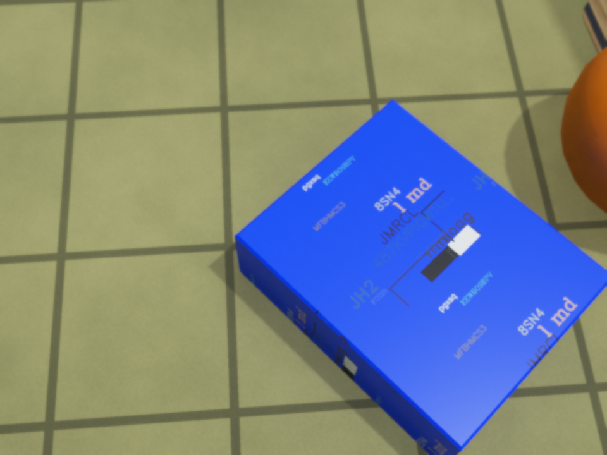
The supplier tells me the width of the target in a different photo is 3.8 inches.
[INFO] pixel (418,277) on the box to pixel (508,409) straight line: 2 inches.
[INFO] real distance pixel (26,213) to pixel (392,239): 5 inches.
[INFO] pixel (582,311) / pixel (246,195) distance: 4 inches.
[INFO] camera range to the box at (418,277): 8 inches.
